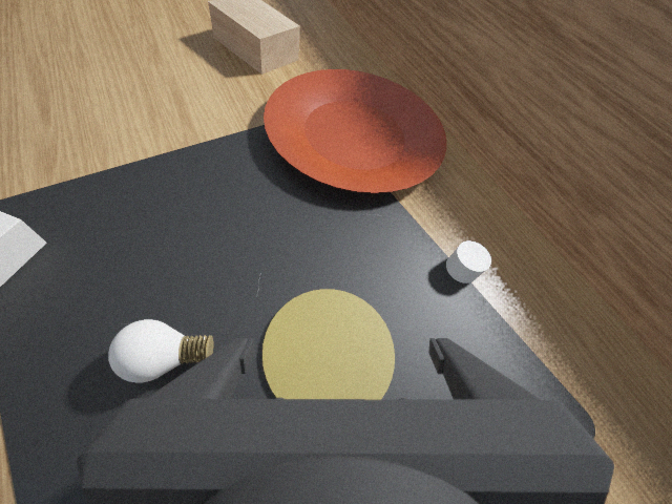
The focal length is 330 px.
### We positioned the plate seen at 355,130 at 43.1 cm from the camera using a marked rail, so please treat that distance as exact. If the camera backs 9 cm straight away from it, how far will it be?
Going by the figure you gave, it's 52.1 cm.

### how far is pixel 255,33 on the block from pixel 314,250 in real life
Straight line: 32.8 cm.

